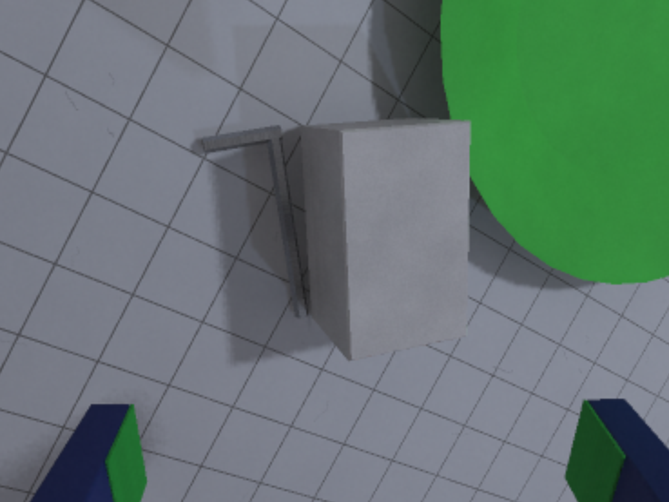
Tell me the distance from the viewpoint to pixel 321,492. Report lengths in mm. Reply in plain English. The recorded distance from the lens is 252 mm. Pixel 321,492 sits 252 mm from the camera.
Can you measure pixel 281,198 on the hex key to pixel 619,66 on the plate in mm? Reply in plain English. The Euclidean distance from pixel 281,198 on the hex key to pixel 619,66 on the plate measures 168 mm.
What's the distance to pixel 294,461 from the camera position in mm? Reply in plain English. The camera is separated from pixel 294,461 by 243 mm.
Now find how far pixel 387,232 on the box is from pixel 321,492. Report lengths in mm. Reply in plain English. In the real scene, pixel 387,232 on the box and pixel 321,492 are separated by 141 mm, point to point.
